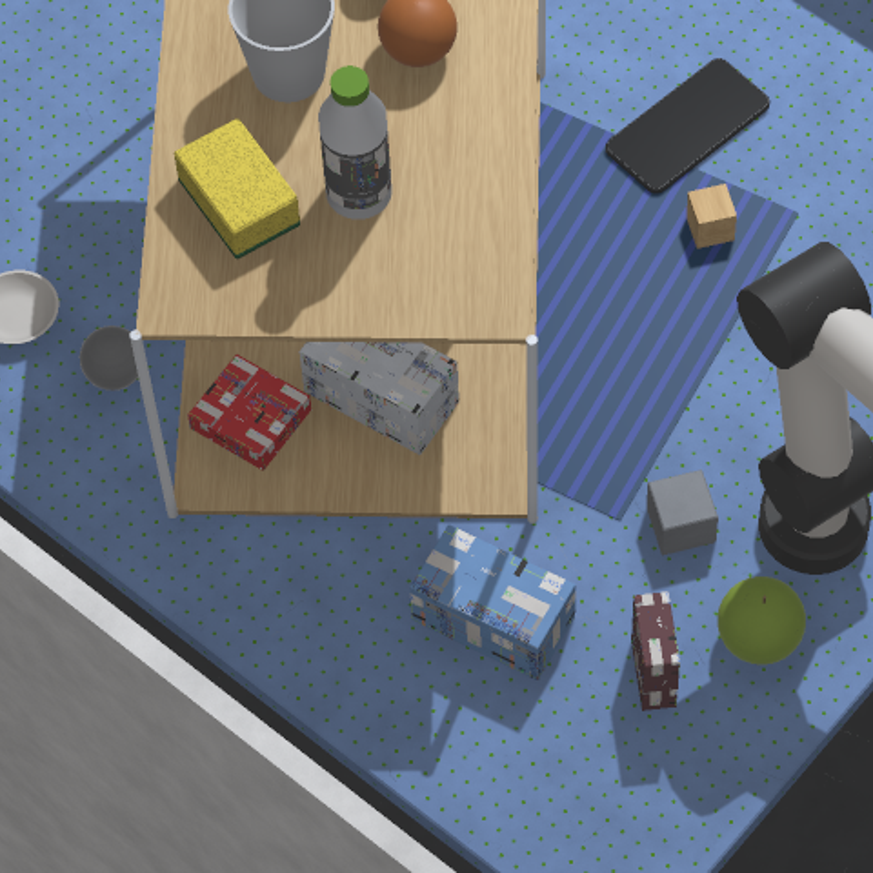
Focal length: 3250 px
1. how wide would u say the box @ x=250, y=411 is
It's about 0.09 m across.
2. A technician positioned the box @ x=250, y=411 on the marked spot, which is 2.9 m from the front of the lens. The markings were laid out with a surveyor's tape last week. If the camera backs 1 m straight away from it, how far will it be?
It works out to 3.9 m.
